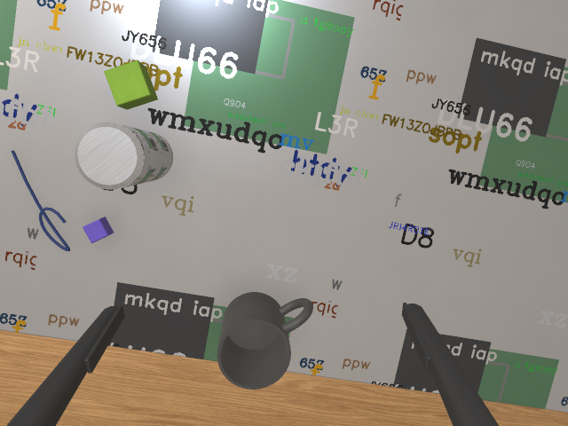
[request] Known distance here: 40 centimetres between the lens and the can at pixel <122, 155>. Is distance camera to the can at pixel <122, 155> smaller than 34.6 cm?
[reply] nope
